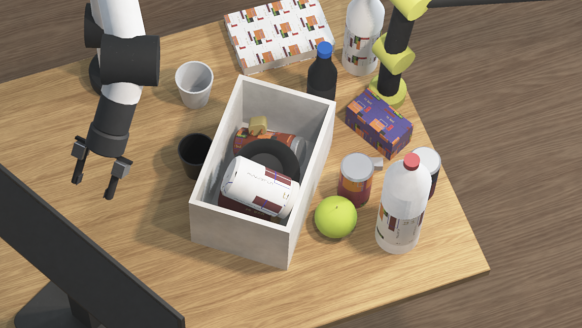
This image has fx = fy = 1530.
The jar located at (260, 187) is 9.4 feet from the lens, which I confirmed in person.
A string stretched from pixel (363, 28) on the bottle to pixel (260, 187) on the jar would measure 1.4 feet.
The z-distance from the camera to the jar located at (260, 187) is 9.4 feet.
